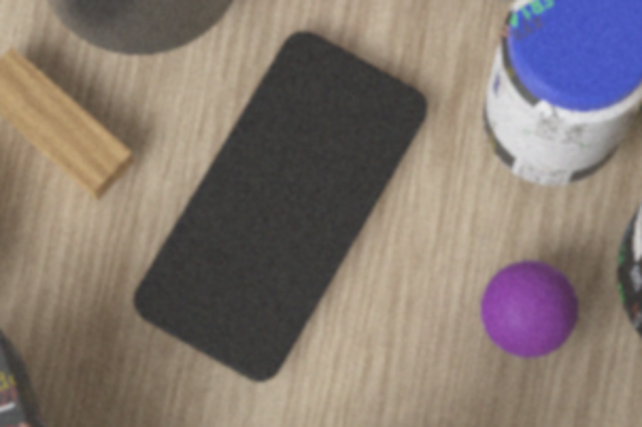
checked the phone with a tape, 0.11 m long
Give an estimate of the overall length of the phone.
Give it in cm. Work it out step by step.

True span: about 11.0 cm (given)
No estimate is needed, so the answer is 11.0 cm.
